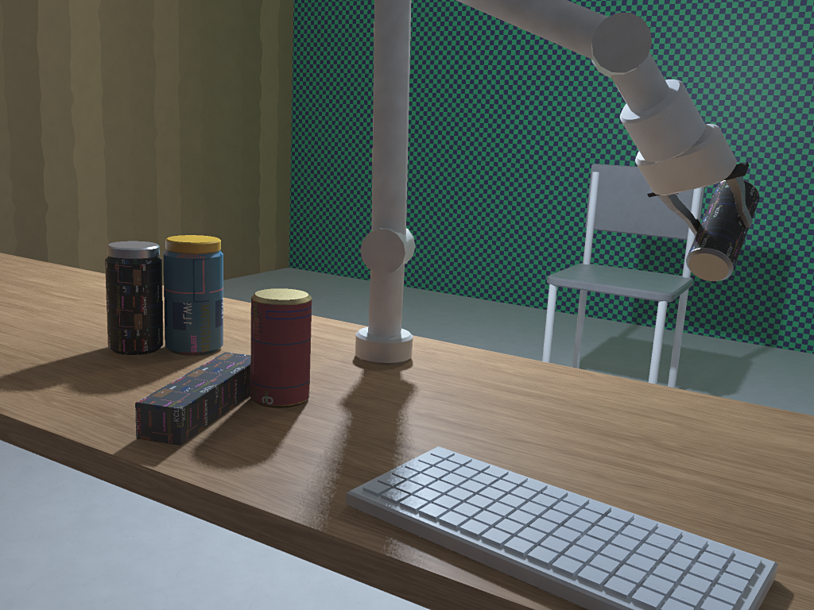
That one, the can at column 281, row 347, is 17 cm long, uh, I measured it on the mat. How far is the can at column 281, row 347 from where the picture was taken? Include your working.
True size ≈ 17.0 cm (as stated)
Endpoints: (279, 407), (281, 288)
Size in the image = √((281 - 279)² + (407 - 288)²) = 119 px
Focal length ≈ 770 px
Depth = focal length × true size / size in the image = 770 × 17.0 / 119 = 110.0 cm
